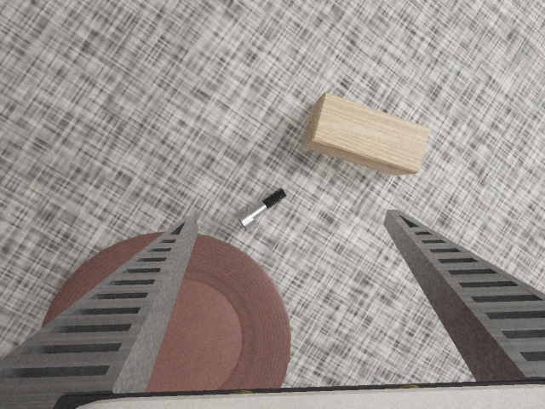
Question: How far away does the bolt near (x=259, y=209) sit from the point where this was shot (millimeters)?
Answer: 198 millimetres

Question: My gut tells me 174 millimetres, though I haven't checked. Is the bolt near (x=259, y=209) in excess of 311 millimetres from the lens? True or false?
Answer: False

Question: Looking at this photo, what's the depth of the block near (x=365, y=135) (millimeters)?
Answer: 190 millimetres

